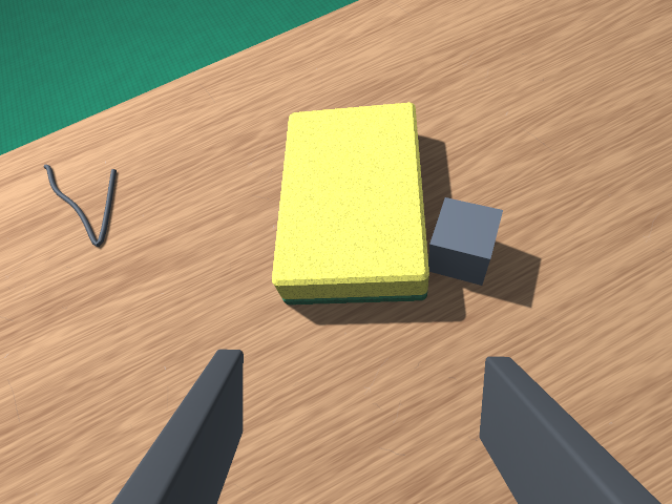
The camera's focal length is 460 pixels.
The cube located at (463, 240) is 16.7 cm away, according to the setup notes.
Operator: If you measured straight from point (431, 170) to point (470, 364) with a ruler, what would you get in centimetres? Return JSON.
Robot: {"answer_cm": 9}
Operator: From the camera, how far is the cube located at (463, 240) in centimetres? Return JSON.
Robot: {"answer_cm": 16.7}
